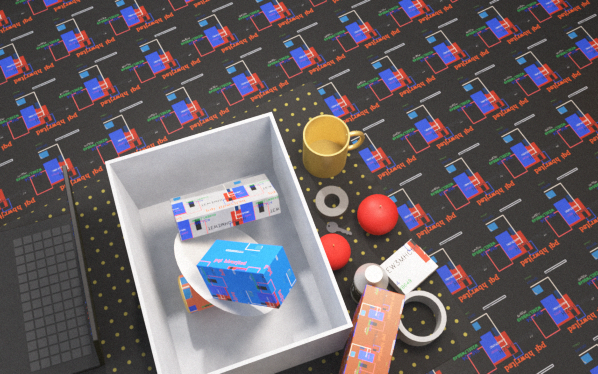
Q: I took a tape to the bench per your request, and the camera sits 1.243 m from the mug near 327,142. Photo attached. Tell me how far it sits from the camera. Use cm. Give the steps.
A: Depth = 124.3 cm (from the question)
Answer: 124.3 cm
